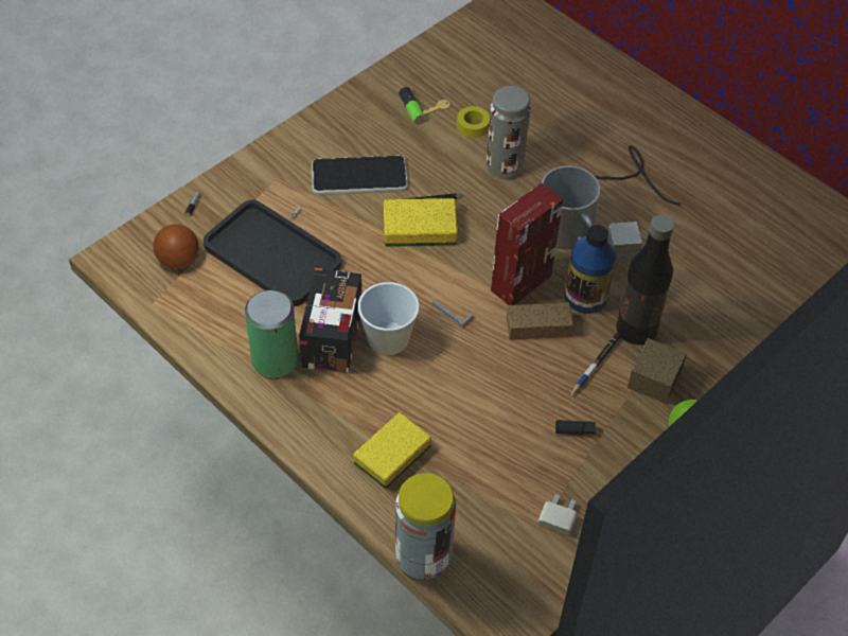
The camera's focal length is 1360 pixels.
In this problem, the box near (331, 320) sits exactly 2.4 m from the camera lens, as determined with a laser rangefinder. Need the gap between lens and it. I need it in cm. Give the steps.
Depth ≈ 240.0 cm (your figure)
So the depth is 240.0 cm.
